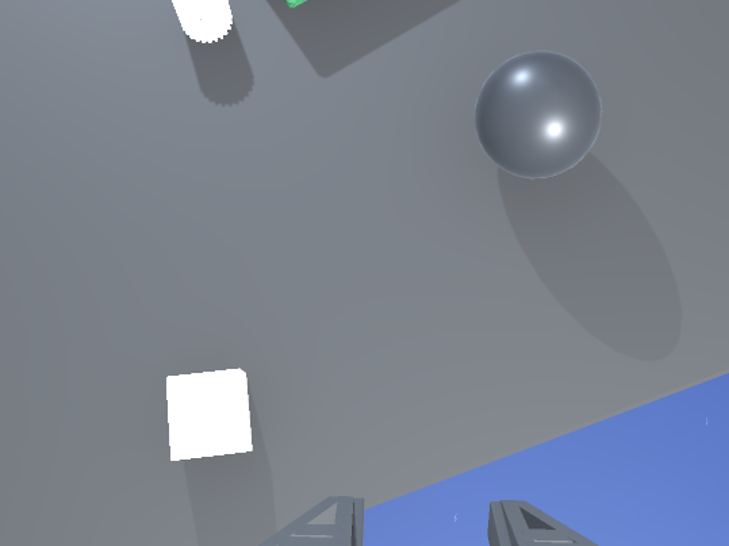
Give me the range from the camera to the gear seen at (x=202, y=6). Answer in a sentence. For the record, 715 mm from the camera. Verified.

Relative to the camera, the gear seen at (x=202, y=6) sits at a depth of 715 mm.

